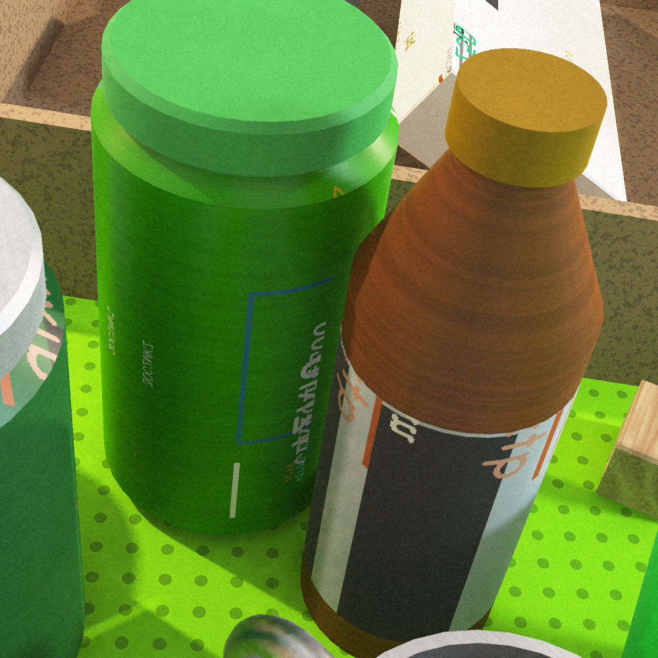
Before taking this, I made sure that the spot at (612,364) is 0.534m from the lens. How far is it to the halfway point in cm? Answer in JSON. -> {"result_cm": 26.7}
